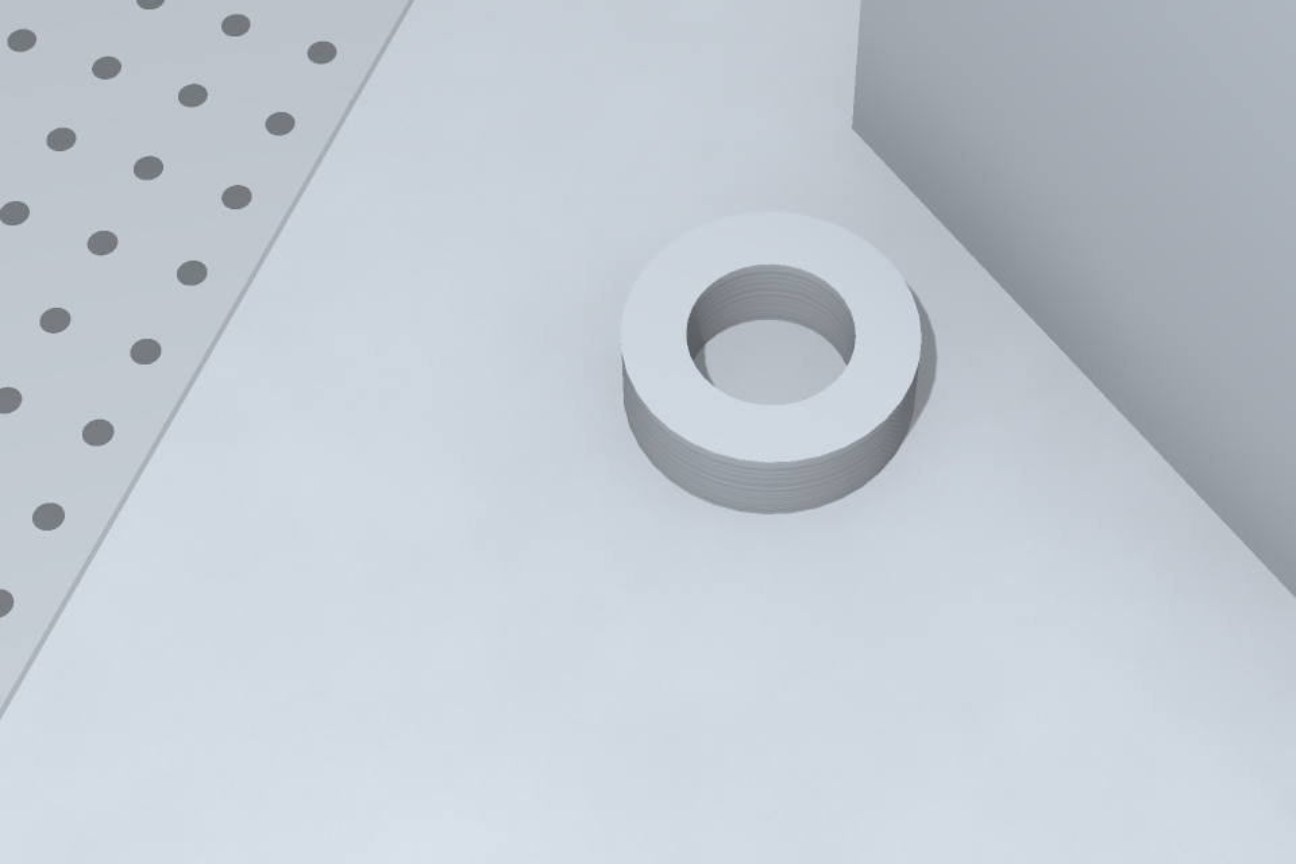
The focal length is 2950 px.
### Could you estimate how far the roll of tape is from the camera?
57.1 cm

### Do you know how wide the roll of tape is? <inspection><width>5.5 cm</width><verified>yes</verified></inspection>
5.5 cm

